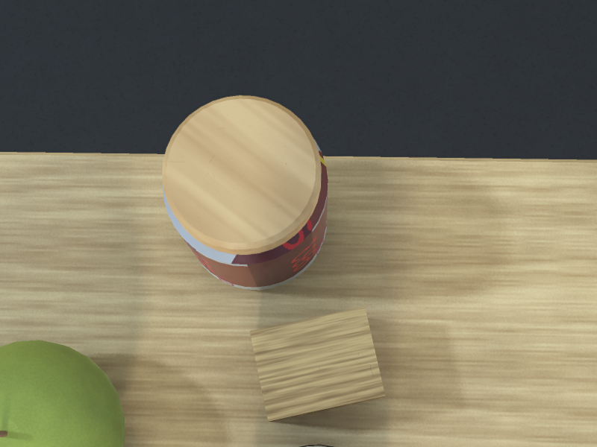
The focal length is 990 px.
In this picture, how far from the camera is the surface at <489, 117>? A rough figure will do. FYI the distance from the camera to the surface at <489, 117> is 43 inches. 43 inches.
